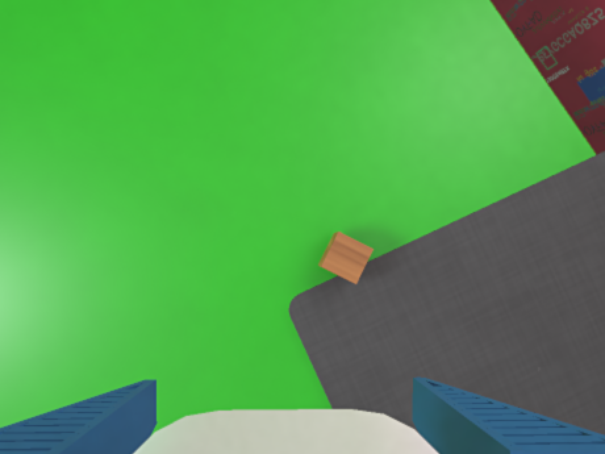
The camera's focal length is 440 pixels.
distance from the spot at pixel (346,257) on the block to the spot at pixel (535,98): 18 centimeters
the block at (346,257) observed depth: 27 centimeters
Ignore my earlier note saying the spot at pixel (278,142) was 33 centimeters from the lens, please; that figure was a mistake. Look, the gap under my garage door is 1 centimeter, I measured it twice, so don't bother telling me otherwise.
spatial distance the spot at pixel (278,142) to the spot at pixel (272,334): 13 centimeters
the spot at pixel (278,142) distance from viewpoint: 30 centimeters
